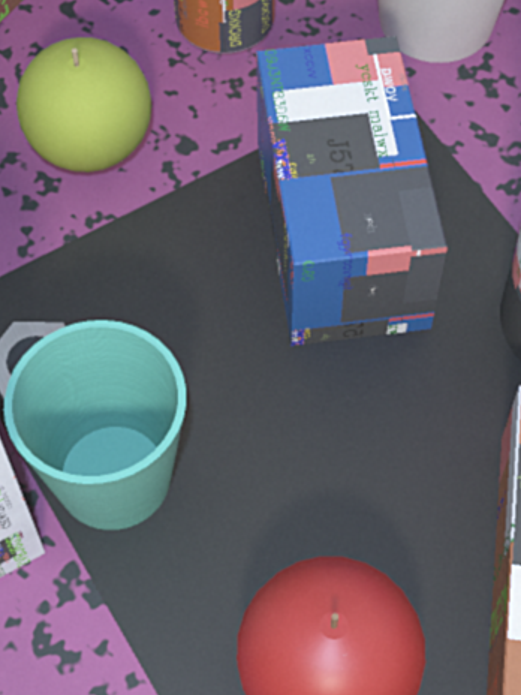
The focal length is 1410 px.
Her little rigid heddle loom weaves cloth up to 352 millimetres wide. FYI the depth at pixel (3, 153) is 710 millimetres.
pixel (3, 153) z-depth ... 710 millimetres.
